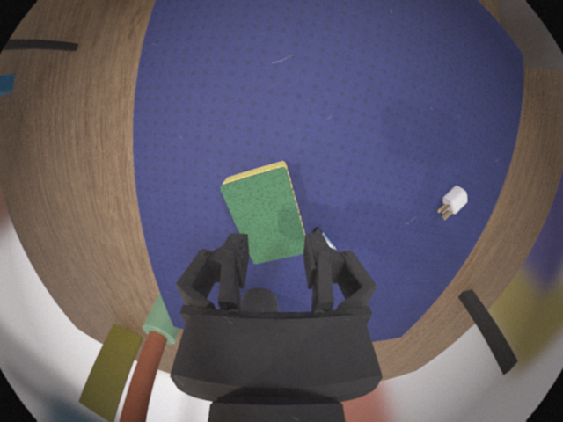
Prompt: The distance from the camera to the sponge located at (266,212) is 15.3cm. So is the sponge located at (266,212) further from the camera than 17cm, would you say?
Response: No.

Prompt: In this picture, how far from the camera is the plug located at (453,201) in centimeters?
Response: It's 15.5cm away.

